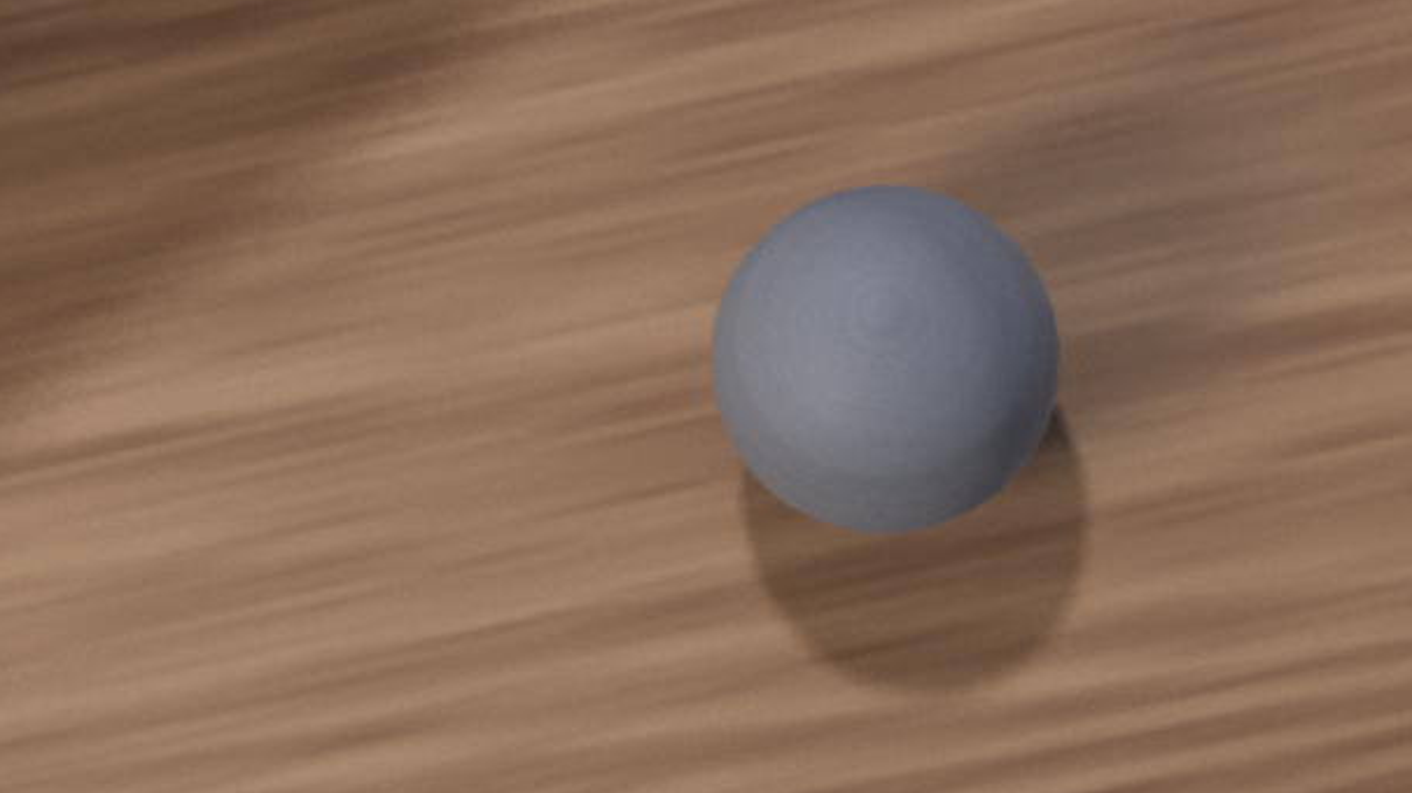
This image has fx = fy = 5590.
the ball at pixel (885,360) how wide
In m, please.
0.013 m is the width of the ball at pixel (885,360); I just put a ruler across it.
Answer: 0.013 m
